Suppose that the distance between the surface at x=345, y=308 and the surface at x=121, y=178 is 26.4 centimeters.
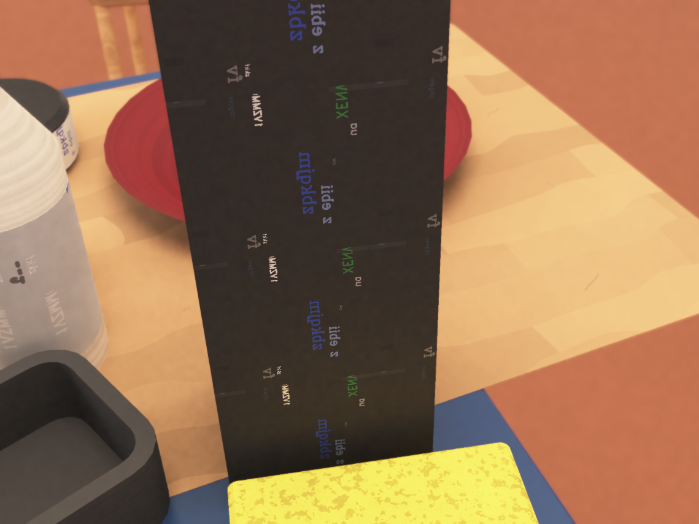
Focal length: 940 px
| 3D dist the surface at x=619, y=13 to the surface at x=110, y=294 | 303 centimeters |
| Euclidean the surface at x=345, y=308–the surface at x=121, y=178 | 26.4 centimeters |
